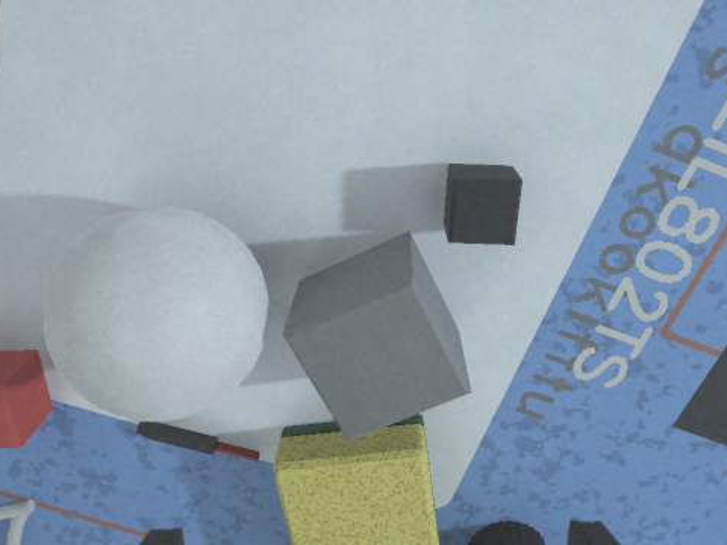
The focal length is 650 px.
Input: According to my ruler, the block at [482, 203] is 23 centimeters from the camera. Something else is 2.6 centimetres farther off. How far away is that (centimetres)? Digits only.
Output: 25.6
